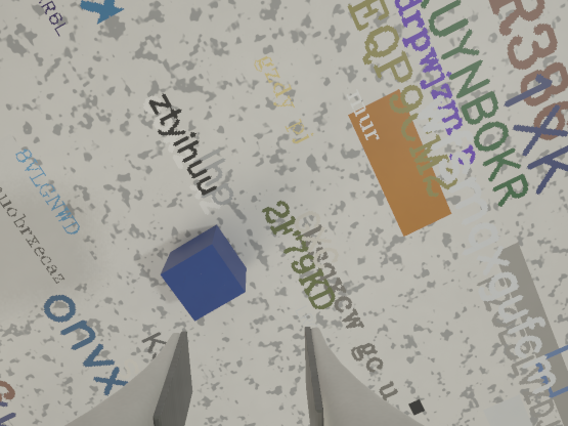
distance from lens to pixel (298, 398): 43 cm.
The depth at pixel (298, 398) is 43 cm.
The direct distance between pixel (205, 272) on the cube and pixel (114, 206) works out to 9 cm.
